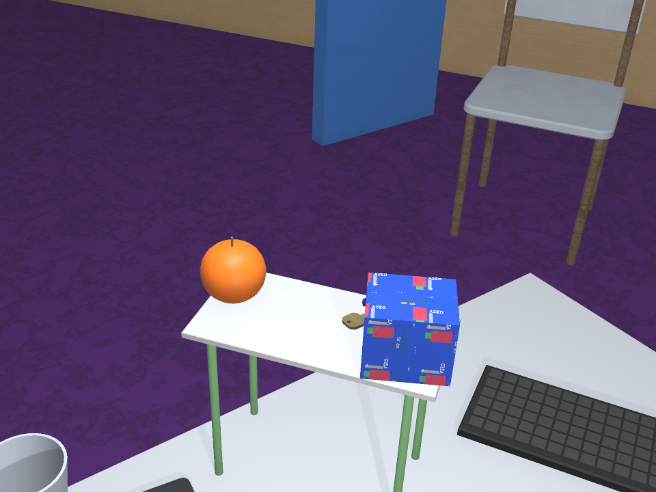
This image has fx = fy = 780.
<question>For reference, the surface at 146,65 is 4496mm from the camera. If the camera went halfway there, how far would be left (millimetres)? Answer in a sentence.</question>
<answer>That comes to 2248mm.</answer>
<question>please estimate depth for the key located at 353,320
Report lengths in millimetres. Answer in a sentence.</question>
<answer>The camera is separated from the key located at 353,320 by 938mm.</answer>
